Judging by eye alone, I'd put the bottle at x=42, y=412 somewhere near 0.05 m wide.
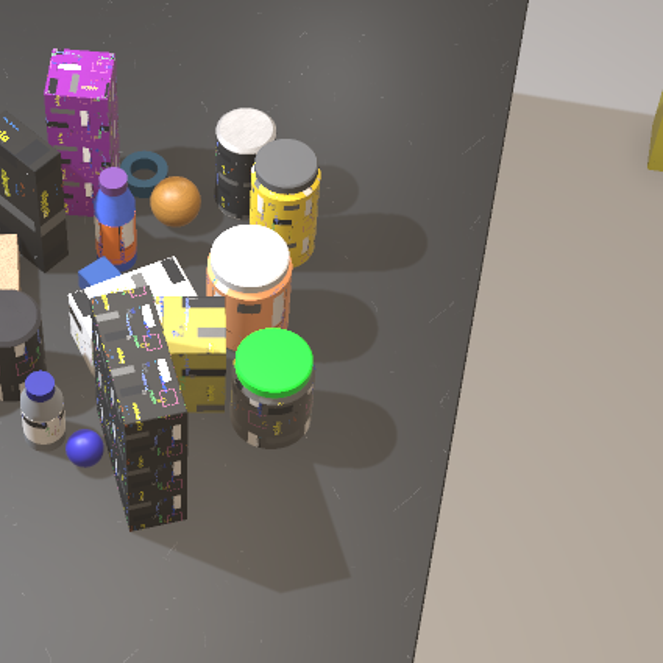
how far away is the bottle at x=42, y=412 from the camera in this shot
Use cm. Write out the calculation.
True size ≈ 4.1 cm
Edges: (23, 413), (63, 409)
Size in pixels = √((63 − 23)² + (413 − 409)²) = 40 px
Focal length ≈ 2020 px
Distance = focal length × true size / size in pixels = 2020 × 4.1 / 40 = 207.1 cm
